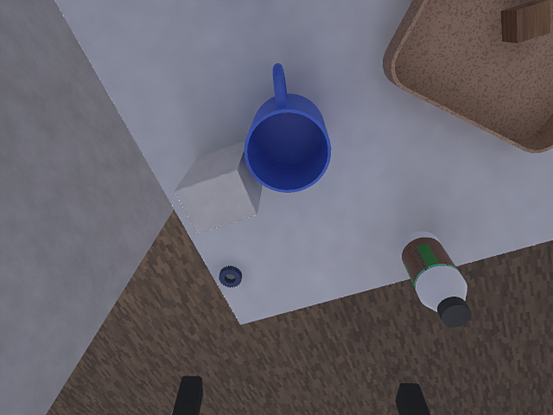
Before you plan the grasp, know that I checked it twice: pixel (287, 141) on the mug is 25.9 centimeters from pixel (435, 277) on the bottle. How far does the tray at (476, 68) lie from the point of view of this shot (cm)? 45 centimeters
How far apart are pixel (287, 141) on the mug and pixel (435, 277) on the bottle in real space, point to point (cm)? 25.9 centimeters
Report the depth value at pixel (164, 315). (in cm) 190.5 centimeters
